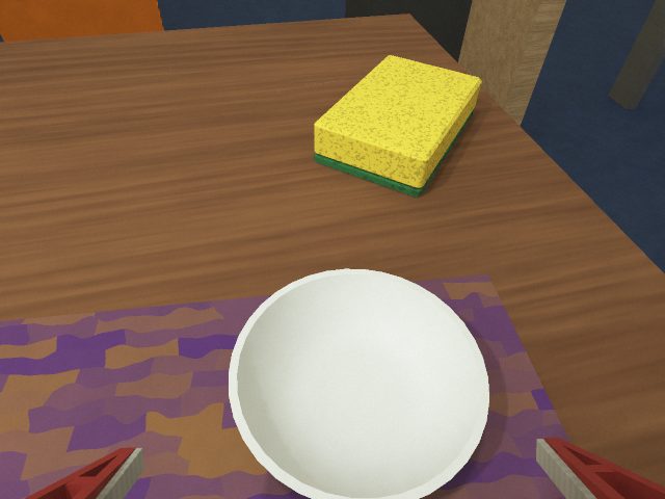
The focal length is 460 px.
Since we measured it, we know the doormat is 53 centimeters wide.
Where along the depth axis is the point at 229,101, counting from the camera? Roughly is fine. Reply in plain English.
It's 34 centimeters away.

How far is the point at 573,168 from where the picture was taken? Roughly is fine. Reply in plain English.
186 centimeters or so.

